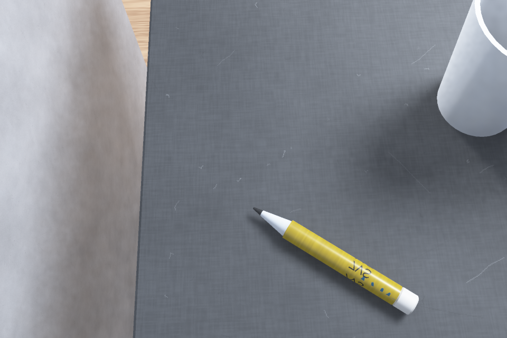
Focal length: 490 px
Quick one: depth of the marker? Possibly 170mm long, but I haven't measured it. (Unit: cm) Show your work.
Real size ≈ 12.0 cm
Endpoints: (253, 208), (415, 307)
Size in the image = √((415 − 253)² + (307 − 208)²) = 190 px
Distance = focal length × real size ÷ size in the image = 490 × 12.0 ÷ 190 = 30.9 cm
